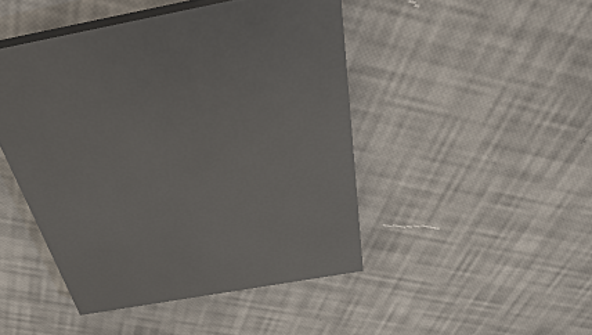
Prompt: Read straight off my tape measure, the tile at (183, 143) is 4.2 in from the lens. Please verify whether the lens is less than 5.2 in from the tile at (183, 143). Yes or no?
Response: Yes

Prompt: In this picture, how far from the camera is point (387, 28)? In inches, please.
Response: 4.1 in from the camera.

